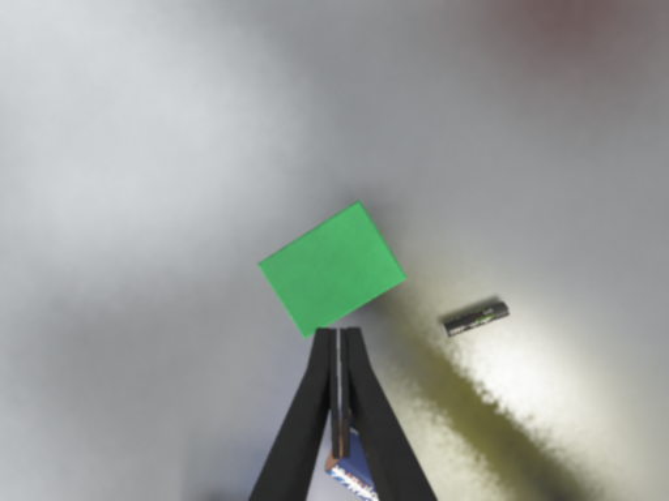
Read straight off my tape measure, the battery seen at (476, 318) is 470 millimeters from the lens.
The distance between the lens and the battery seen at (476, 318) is 470 millimeters.
